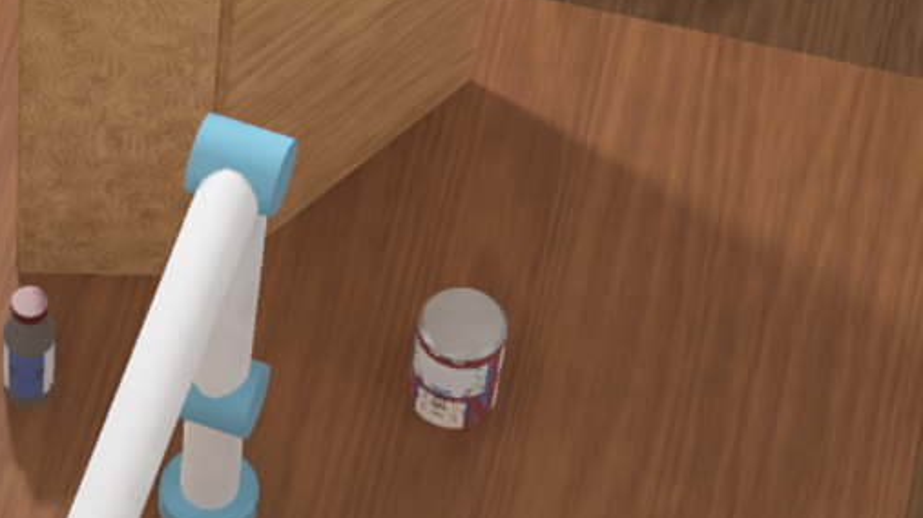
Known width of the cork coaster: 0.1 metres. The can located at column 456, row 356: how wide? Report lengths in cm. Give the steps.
Depth ≈ 352.8 cm
Edge pixels: (415, 351), (500, 363)
Size in the image = √((500 − 415)² + (363 − 351)²) = 86 px
Focal length ≈ 4280 px
Actual size = depth × size in the image ÷ focal length = 352.8 × 86 ÷ 4280 = 7.1 cm
